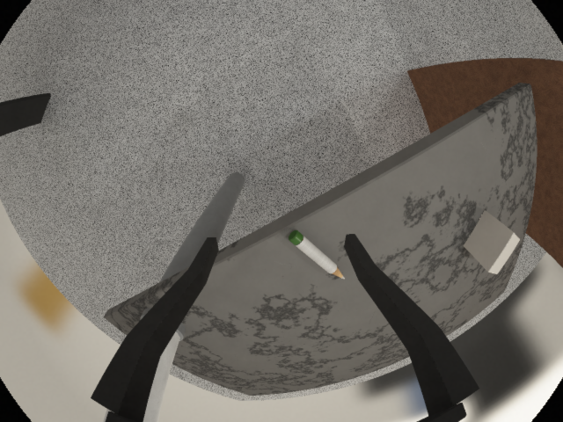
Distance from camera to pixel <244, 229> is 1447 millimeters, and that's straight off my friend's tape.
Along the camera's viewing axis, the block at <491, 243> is 219 millimeters out.
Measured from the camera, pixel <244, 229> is 1447 millimeters away.
